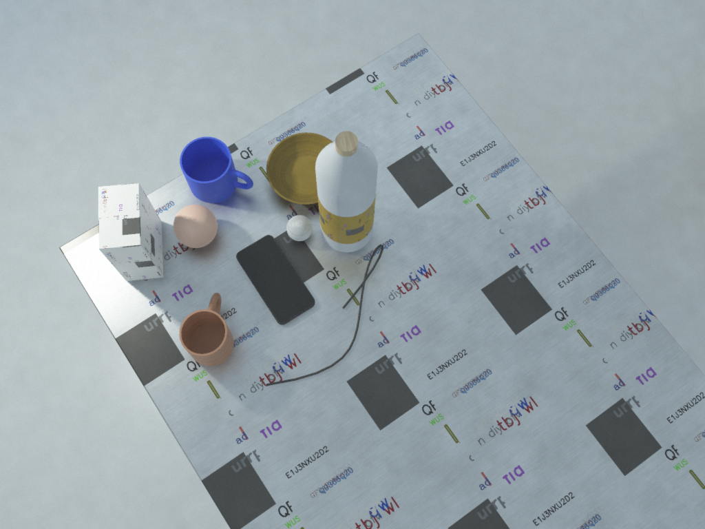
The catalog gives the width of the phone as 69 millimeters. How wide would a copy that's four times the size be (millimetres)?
Going by the figure you gave, it's 276 mm.
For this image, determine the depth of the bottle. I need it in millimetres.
1106 mm from the camera.
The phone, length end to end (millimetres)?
It's 141 mm long.
